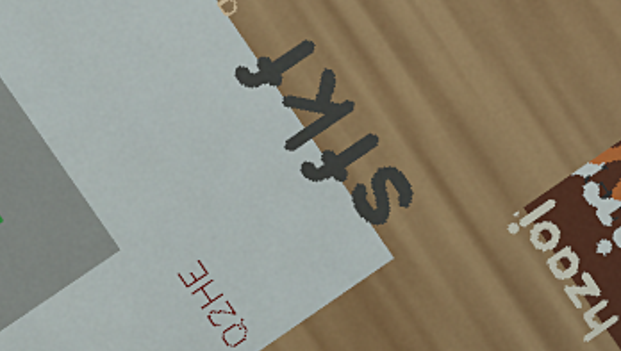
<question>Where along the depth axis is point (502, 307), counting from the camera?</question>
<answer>199 millimeters</answer>
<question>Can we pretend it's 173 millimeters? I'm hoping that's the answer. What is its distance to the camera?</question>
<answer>199 millimeters</answer>
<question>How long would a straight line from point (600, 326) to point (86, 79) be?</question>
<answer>85 millimeters</answer>
